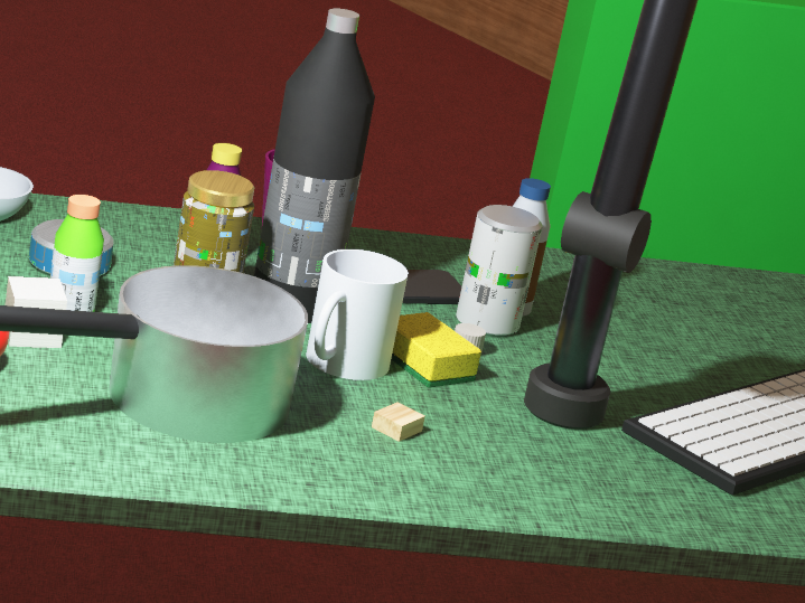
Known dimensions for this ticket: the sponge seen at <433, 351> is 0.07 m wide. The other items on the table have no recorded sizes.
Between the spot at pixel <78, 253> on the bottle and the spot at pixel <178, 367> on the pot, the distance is 0.18 m.
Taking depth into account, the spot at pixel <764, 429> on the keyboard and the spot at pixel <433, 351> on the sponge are 0.26 m apart.
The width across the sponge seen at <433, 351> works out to 0.07 m.
